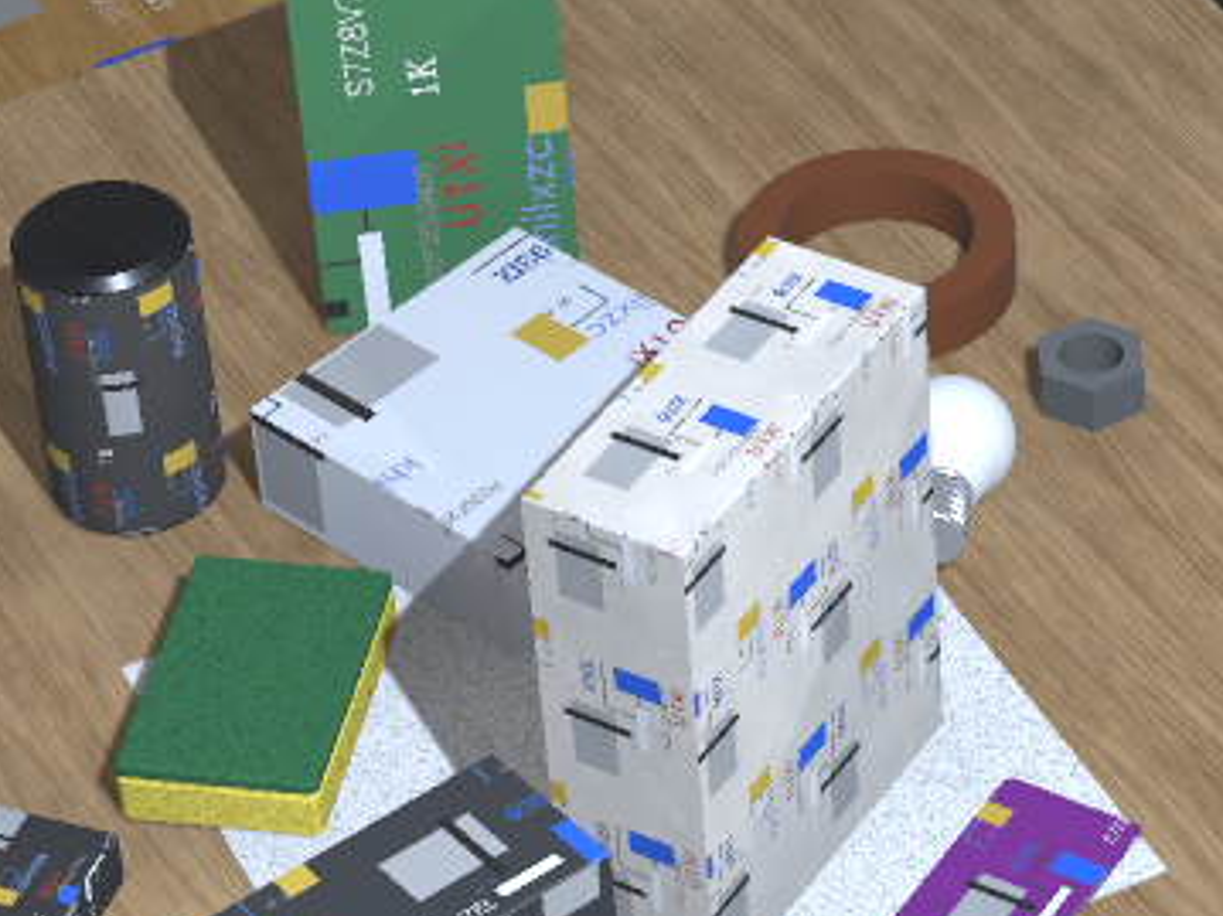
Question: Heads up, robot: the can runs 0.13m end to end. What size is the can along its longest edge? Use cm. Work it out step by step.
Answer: Real span = 13.0 cm (as stated)
No estimate is needed, so the answer is 13.0 cm.
